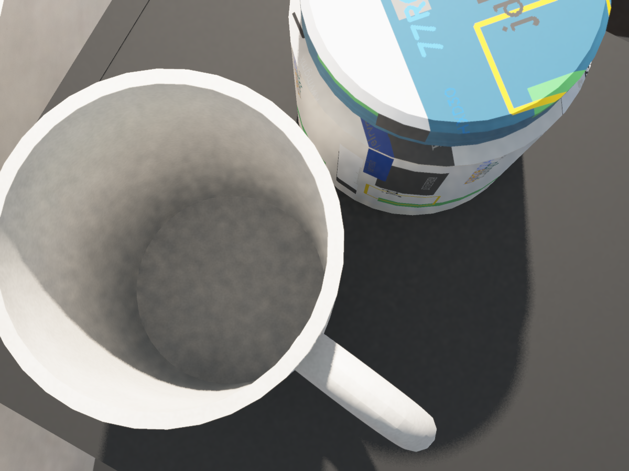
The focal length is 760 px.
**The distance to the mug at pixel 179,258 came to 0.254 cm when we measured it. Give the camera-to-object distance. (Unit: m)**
Roughly 0.254 m. The 0.254 cm figure must have the wrong number or unit.

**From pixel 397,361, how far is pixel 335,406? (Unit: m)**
about 0.026 m

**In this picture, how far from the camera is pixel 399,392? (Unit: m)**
about 0.159 m

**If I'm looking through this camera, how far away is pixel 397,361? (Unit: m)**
about 0.252 m

